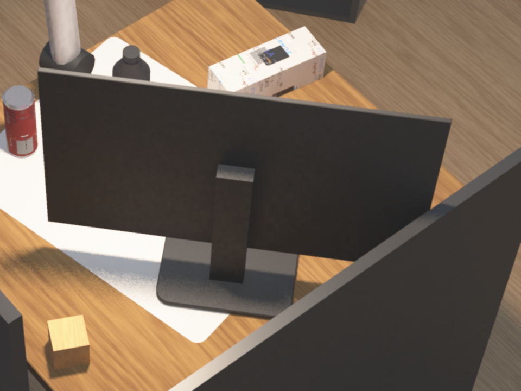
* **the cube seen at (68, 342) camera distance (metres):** 2.51
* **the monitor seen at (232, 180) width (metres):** 0.56
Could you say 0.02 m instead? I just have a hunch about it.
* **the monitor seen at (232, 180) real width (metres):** 0.56
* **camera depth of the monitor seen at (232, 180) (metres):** 2.42
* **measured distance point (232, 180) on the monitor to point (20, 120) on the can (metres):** 0.46
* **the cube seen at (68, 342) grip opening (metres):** 0.06
